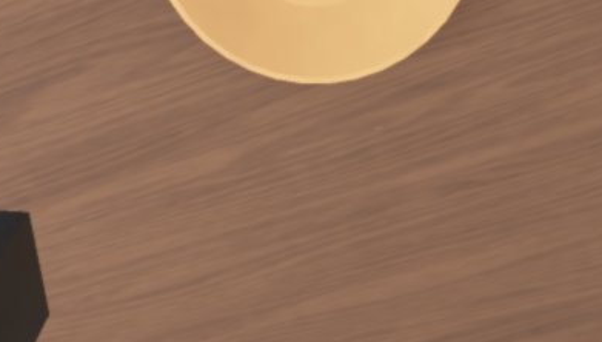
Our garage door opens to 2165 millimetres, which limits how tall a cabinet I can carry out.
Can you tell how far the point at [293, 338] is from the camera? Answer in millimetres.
491 millimetres from the camera.
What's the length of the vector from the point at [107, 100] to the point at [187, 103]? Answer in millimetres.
It comes to 43 millimetres.
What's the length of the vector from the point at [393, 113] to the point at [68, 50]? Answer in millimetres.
Just about 173 millimetres.
